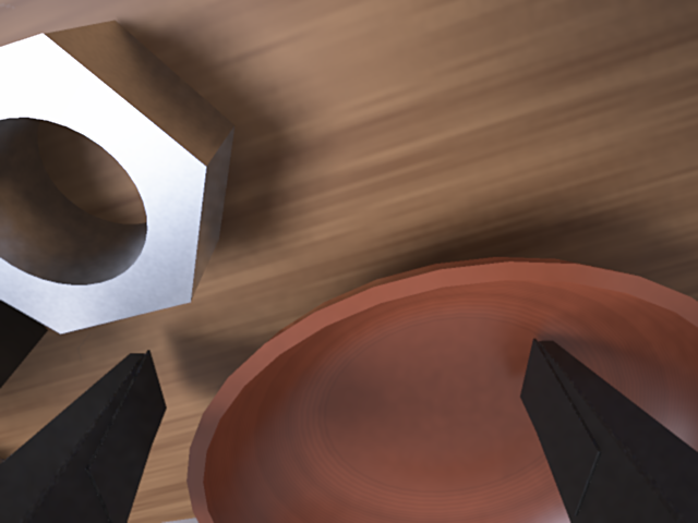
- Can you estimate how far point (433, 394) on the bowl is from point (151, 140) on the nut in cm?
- ~7.9 cm
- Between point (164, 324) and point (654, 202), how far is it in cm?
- ~10 cm
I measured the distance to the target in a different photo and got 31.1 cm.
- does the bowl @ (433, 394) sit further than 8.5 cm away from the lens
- yes
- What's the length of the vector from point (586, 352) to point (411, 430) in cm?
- ~4.3 cm
